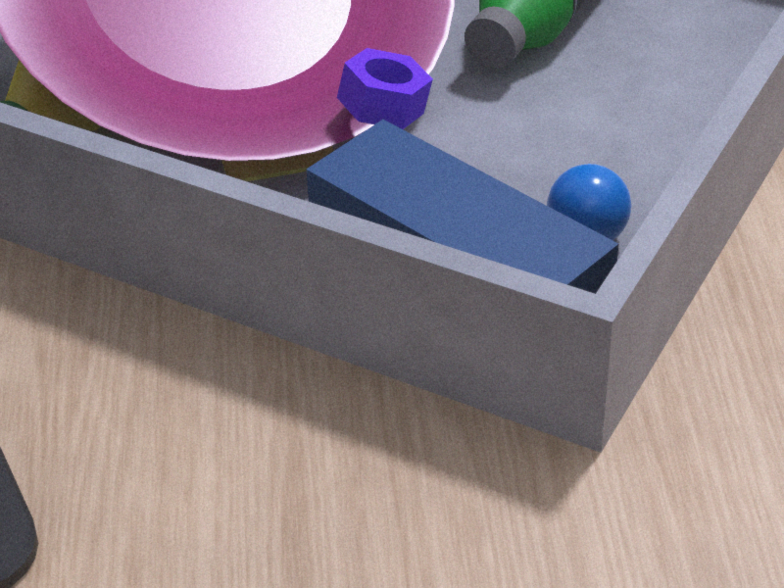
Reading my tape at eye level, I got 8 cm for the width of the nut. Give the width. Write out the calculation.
Real span = 8.0 cm (your figure)
So the width is 8.0 cm.
